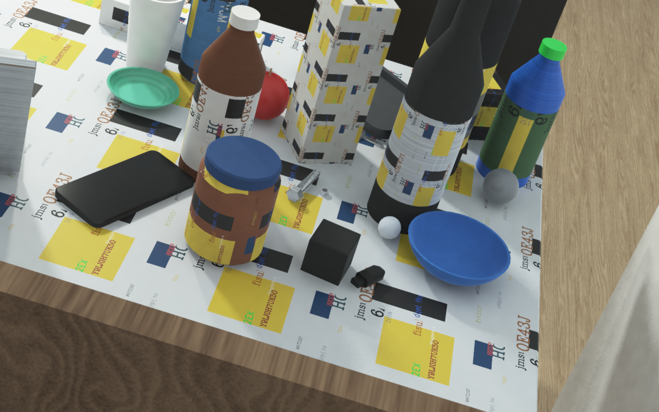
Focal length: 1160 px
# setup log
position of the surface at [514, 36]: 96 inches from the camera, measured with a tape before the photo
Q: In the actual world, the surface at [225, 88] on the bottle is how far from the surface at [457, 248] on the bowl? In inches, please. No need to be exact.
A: 17
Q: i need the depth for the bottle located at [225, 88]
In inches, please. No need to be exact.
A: 63
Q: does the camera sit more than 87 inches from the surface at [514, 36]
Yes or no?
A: yes
